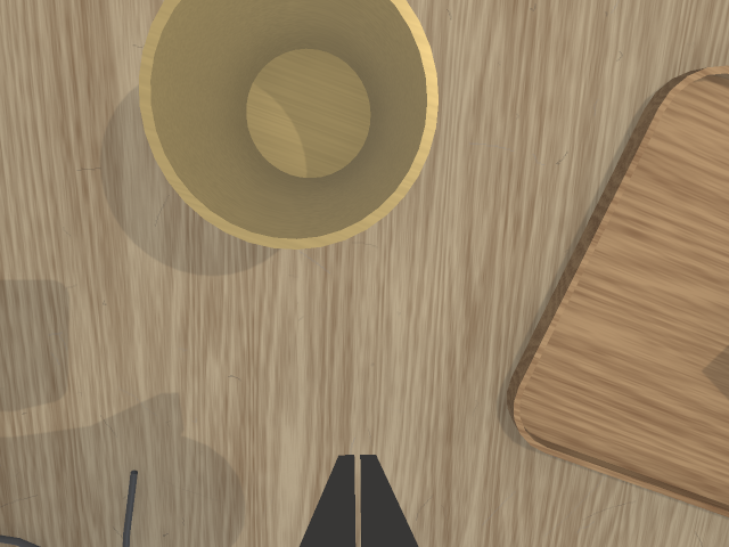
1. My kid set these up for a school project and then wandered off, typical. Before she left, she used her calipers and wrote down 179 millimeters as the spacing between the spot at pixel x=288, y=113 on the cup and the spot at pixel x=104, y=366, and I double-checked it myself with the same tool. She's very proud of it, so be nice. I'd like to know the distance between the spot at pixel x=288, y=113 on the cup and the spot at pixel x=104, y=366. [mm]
I get 179 millimeters.
